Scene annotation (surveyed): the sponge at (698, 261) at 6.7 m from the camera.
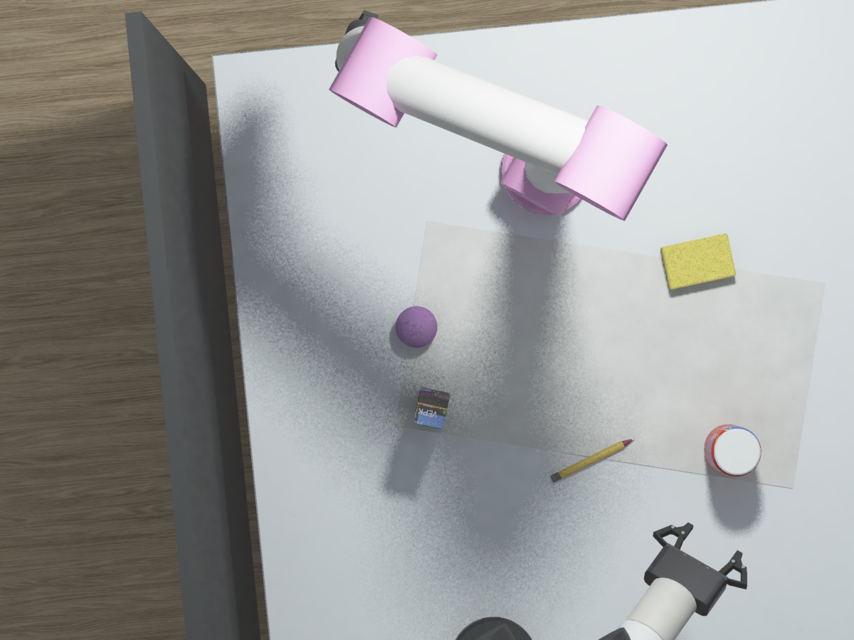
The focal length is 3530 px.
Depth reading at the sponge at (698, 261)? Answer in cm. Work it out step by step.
Depth = 670.0 cm (your figure)
No estimate is needed, so the answer is 670.0 cm.
